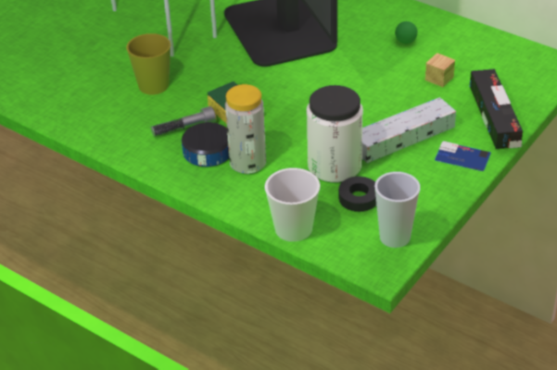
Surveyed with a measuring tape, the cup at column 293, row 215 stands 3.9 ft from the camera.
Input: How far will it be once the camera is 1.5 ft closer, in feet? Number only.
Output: 2.4
